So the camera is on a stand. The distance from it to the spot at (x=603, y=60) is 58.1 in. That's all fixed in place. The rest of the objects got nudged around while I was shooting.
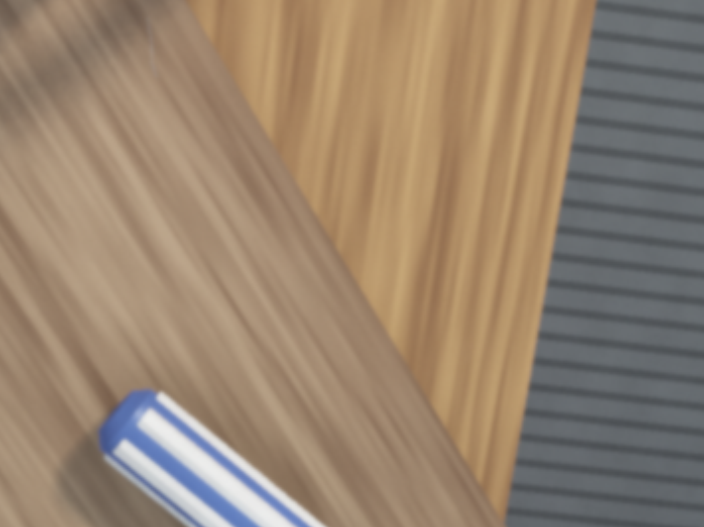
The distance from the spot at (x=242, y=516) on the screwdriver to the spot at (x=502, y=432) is 3.6 in.
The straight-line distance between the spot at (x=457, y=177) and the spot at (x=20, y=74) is 5.5 in.
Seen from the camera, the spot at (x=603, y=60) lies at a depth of 58.1 in.
